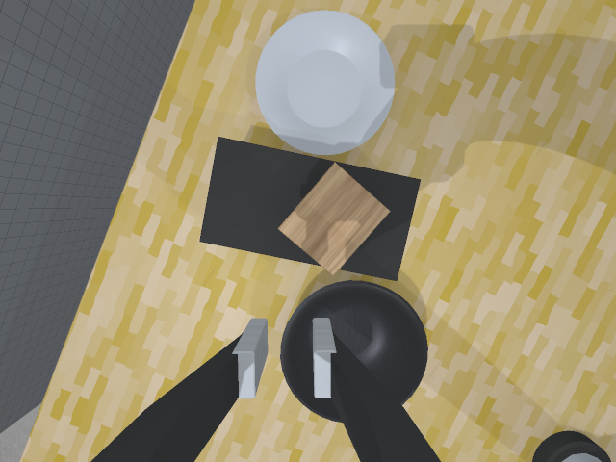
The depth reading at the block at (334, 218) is 0.24 m.
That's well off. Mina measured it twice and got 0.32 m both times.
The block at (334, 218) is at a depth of 0.32 m.
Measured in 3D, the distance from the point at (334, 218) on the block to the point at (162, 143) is 0.32 m.
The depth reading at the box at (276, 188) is 0.36 m.
